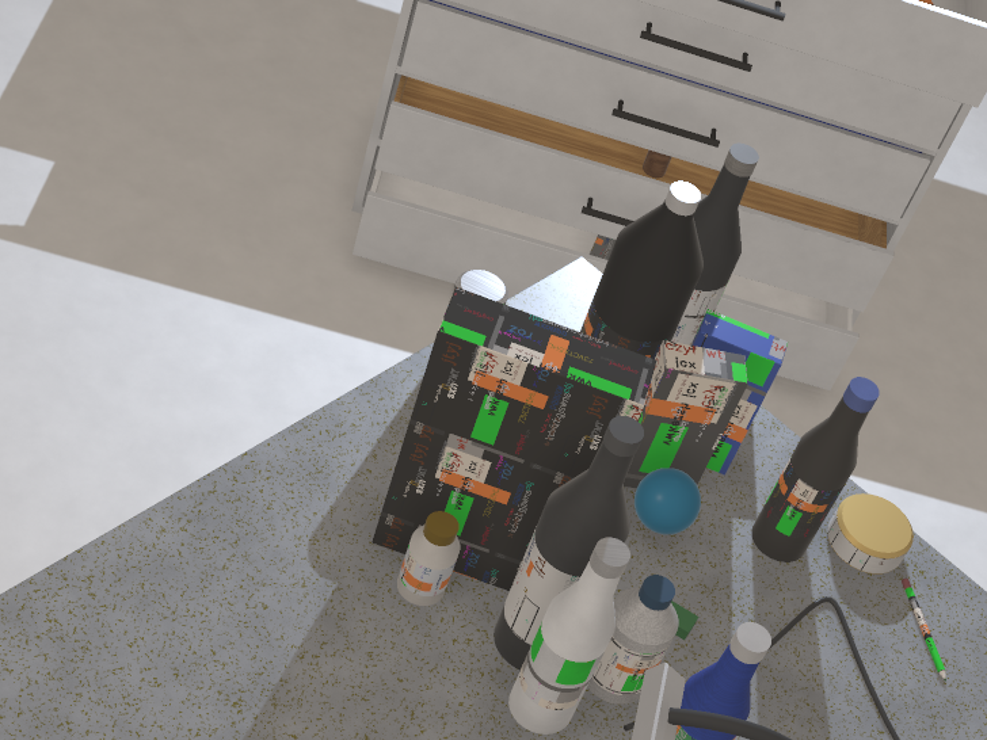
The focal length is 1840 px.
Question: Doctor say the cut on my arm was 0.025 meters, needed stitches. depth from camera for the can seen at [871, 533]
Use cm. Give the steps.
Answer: Actual span ≈ 8.2 cm
Edges: (837, 511), (903, 555)
Span in pixels = √((903 - 837)² + (555 - 511)²) = 79 px
Distance = focal length × actual span / span in pixels = 1840 × 8.2 / 79 = 191.0 cm
